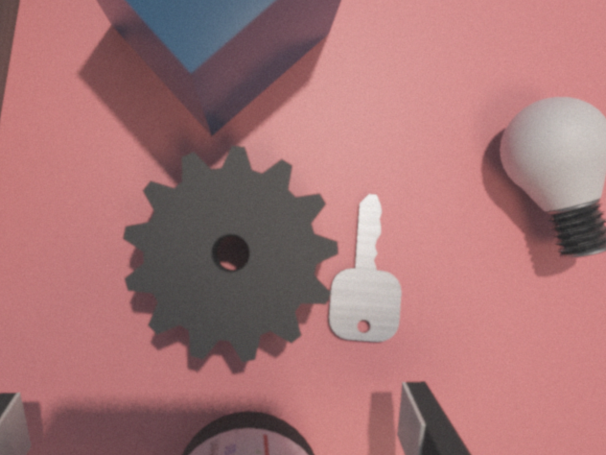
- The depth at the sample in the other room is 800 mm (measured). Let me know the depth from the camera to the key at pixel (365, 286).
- ~152 mm
